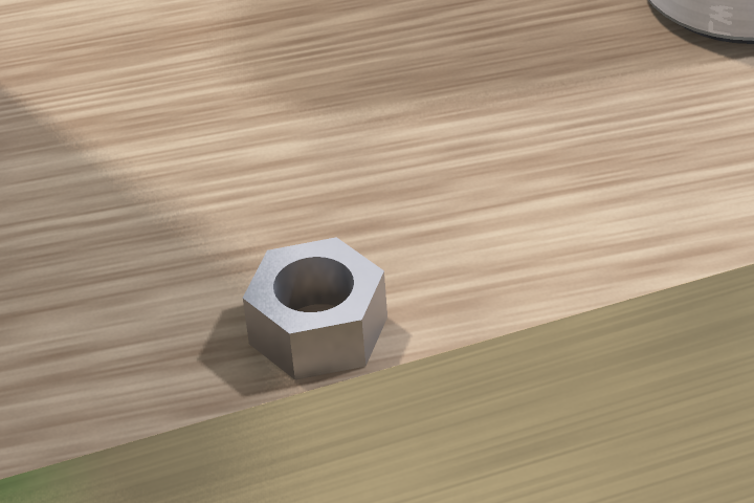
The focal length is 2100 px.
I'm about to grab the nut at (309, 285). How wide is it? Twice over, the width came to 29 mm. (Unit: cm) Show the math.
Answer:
Actual size = 2.9 cm (given)
Answer: 2.9 cm
